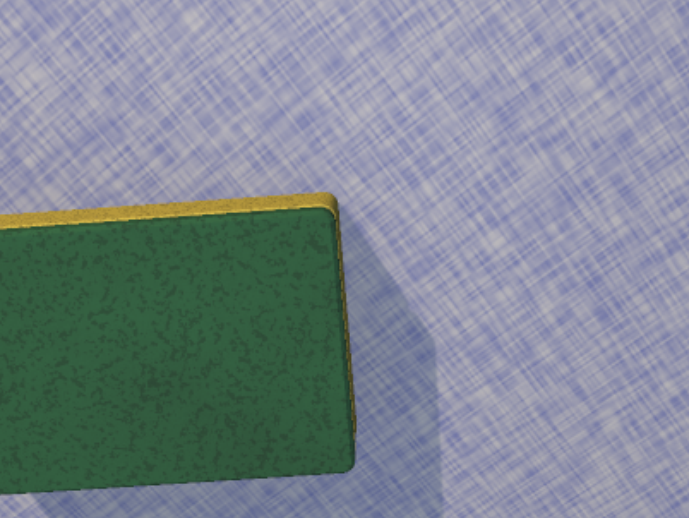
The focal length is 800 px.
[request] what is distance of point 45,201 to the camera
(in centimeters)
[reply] About 21.5 centimetres.
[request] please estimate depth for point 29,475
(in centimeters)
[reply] About 20.7 centimetres.
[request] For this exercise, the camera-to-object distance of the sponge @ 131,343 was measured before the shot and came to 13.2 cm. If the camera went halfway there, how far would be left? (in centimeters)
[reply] 6.6 centimetres.
